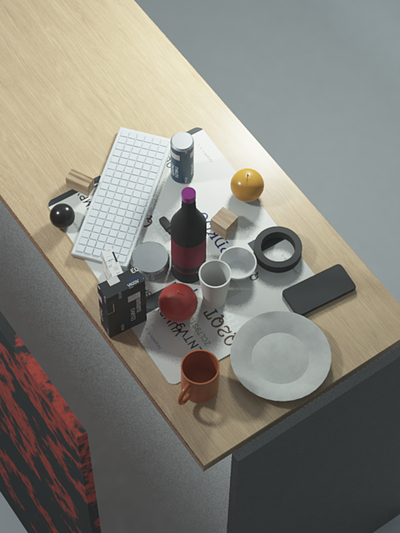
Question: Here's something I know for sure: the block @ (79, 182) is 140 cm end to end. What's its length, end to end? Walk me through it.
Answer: 140 cm can't be right, so I'll go by the picture.
Distance ~ 329.6 cm
Opposite edges: (66, 176), (93, 188)
Apparent size = sqrt((93 - 66)**2 + (188 - 176)**2) = 30 px
Focal length ~ 1460 px
Real size = distance * apparent size / focal length = 329.6 * 30 / 1460 = 6.8 cm
